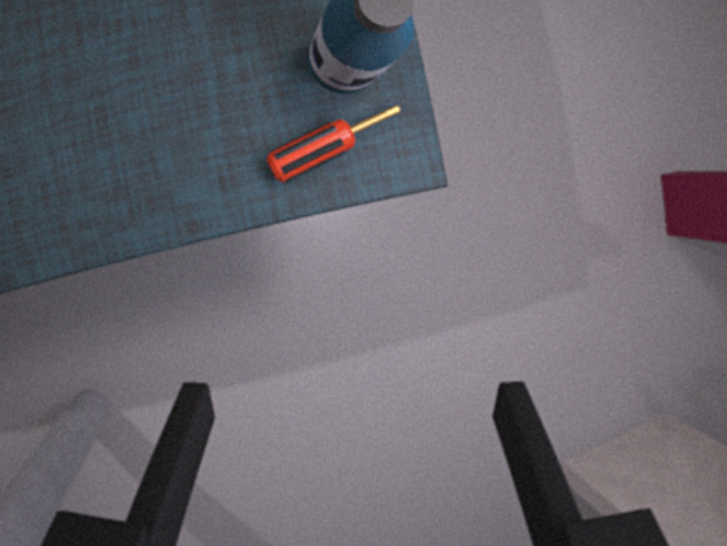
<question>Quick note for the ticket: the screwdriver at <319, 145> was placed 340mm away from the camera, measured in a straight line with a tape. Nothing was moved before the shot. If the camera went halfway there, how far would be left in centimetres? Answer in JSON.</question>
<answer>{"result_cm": 17}</answer>
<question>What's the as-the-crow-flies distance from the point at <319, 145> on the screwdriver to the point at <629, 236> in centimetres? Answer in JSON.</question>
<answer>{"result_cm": 112.3}</answer>
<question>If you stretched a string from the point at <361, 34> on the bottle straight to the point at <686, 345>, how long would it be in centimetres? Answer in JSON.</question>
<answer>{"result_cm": 148.8}</answer>
